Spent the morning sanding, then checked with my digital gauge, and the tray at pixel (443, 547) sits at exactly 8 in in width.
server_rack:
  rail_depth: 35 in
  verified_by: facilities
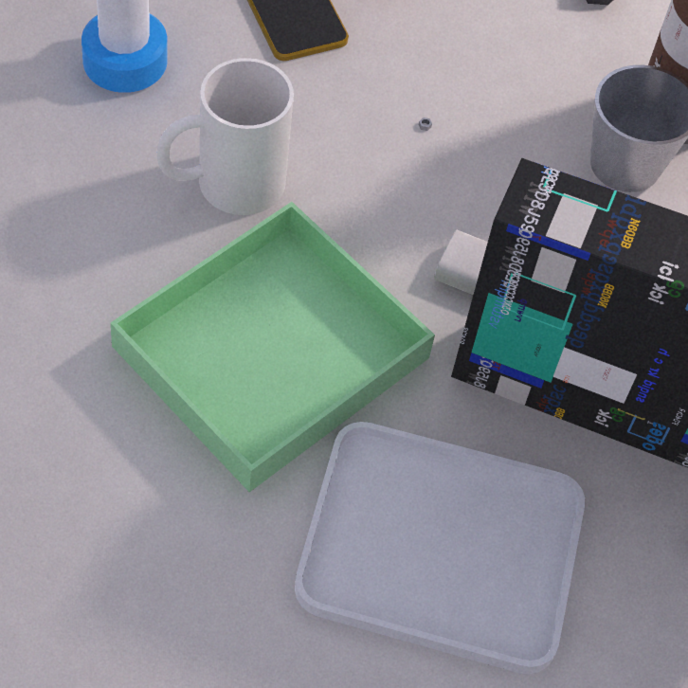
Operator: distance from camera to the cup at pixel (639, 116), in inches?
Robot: approximately 58.1 in
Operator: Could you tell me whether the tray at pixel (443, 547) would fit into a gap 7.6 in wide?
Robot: no
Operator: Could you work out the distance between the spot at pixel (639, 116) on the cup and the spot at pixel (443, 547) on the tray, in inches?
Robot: approximately 18.6 in
